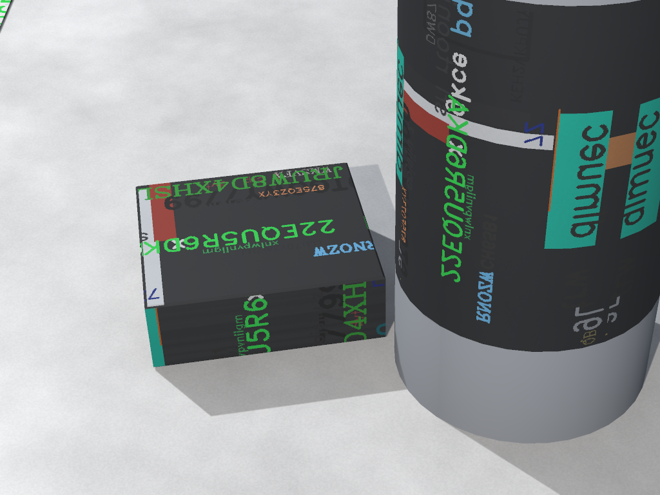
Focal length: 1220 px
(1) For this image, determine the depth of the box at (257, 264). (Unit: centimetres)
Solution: I'd estimate 42.8 cm.
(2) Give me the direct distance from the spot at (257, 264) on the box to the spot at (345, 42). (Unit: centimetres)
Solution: I'd say 22.4 cm.
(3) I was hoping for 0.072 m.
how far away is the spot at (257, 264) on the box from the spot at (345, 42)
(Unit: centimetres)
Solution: Straight line: 22.4 cm.
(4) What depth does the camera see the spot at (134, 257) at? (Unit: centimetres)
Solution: The spot at (134, 257) sits about 48 cm away.
